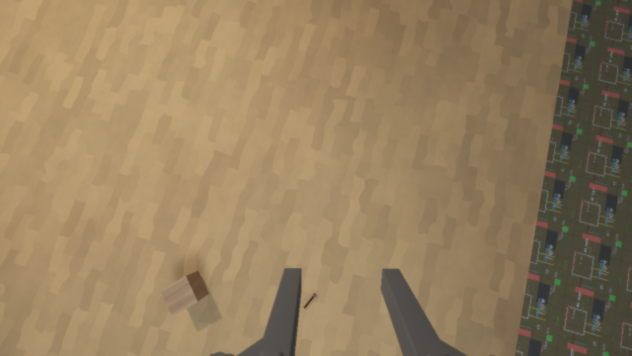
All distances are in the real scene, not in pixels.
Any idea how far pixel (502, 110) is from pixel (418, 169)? 15.4 cm
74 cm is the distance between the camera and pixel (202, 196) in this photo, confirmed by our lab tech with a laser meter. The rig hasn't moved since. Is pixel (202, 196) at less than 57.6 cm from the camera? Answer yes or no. no
